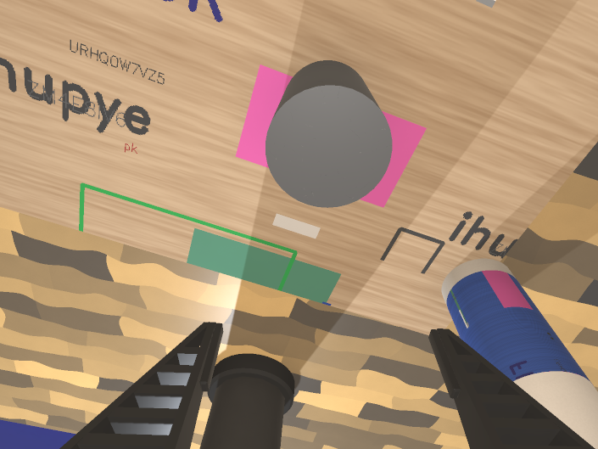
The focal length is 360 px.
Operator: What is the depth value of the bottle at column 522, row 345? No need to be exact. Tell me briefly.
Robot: About 22 centimetres from the camera.
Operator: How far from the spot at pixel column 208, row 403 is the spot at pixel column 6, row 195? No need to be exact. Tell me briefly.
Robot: Approximately 29 centimetres.
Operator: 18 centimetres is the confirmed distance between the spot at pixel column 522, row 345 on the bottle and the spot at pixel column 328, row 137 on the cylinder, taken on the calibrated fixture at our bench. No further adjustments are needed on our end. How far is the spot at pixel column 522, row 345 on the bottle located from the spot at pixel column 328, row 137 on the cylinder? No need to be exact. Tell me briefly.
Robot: It comes to 18 centimetres.
